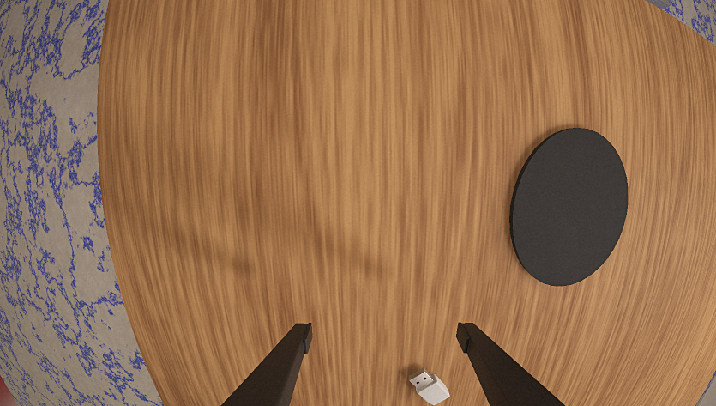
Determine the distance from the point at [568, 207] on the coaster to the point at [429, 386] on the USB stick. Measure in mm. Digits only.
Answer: 142
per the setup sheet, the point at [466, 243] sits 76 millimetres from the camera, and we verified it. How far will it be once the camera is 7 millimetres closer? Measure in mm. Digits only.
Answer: 69
